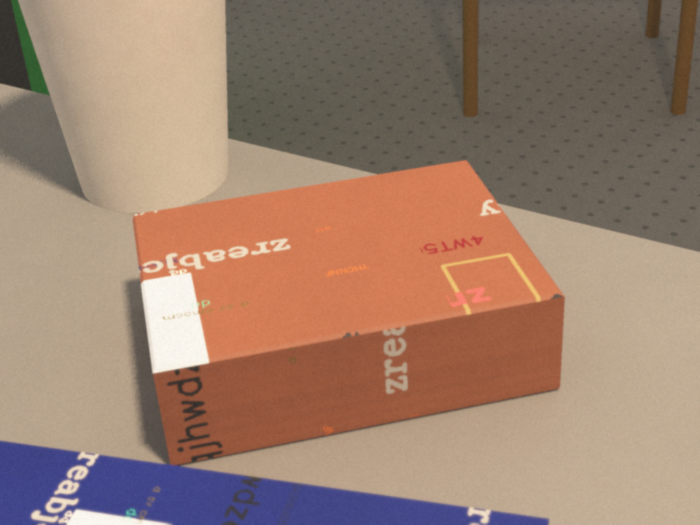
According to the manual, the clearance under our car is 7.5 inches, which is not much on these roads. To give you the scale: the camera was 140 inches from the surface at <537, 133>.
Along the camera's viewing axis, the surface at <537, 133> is 140 inches out.
